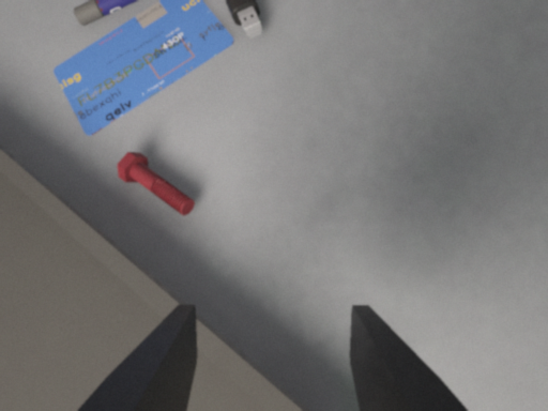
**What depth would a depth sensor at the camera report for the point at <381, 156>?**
20.3 centimetres.

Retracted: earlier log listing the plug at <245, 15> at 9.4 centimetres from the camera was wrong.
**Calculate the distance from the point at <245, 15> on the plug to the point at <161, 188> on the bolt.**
9.5 centimetres.

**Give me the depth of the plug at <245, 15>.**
23.8 centimetres.

